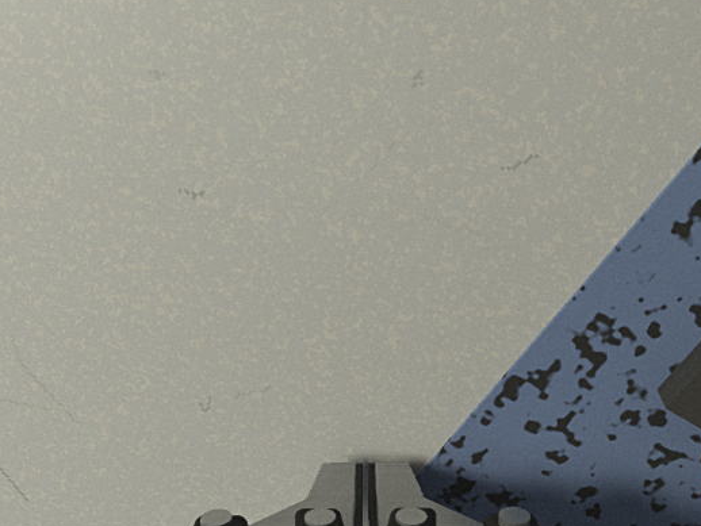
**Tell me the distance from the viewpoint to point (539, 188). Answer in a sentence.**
The depth of point (539, 188) is 10.9 centimetres.

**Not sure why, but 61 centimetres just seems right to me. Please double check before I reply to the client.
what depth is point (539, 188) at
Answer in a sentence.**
Point (539, 188) has a depth from the camera of 10.9 centimetres.

